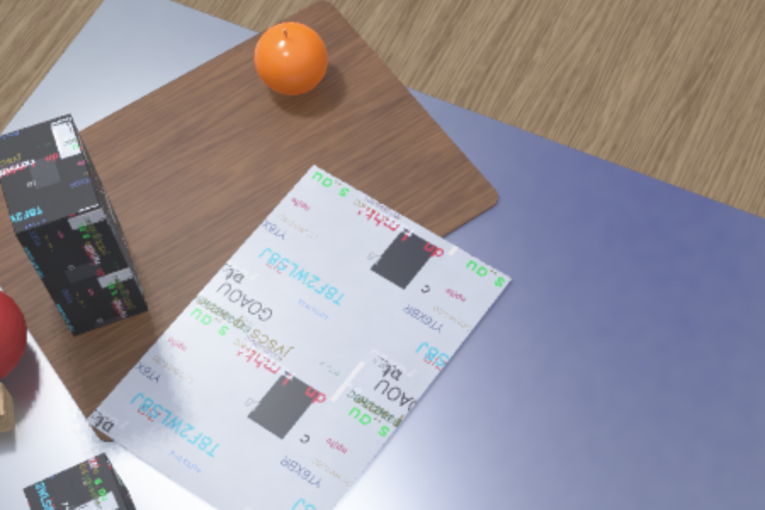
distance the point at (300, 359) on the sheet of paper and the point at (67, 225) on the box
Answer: Approx. 8.6 inches
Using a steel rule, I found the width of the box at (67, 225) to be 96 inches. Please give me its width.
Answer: That 96 inches doesn't fit this picture. I'd estimate 2.8 inches.
